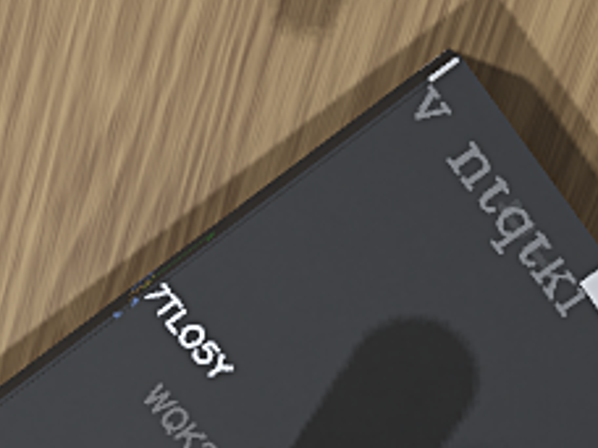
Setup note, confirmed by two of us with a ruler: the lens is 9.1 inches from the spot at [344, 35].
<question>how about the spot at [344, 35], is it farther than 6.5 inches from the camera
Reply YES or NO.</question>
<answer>YES</answer>
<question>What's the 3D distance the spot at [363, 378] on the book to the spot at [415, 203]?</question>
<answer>1.6 inches</answer>
